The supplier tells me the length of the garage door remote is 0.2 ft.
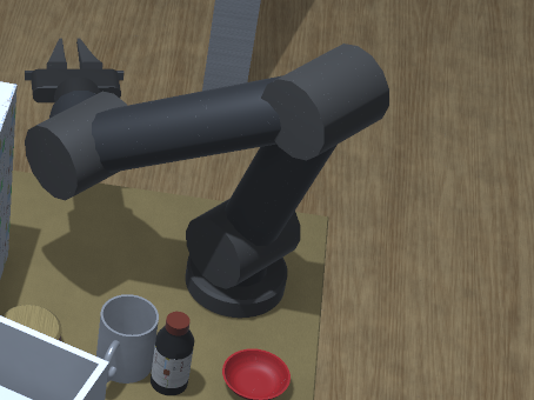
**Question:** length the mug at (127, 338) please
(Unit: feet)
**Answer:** 0.4 ft.

